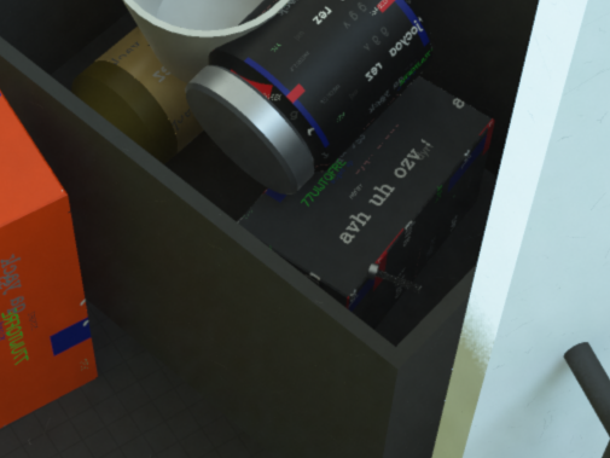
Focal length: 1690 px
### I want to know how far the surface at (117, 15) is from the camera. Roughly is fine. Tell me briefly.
The depth of the surface at (117, 15) is 36 in.

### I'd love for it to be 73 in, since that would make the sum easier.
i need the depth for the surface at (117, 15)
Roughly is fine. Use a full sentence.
The distance between the lens and the surface at (117, 15) is 36 in.

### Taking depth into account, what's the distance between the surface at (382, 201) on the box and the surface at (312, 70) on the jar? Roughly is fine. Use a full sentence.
Taking depth into account, the surface at (382, 201) on the box and the surface at (312, 70) on the jar are 3 in apart.

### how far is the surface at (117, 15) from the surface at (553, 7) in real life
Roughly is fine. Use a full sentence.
In the real scene, the surface at (553, 7) and the surface at (117, 15) are separated by 24 in, point to point.

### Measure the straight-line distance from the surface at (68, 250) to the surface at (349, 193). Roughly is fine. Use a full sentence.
The vector from the surface at (68, 250) to the surface at (349, 193) has a length of 6 in.

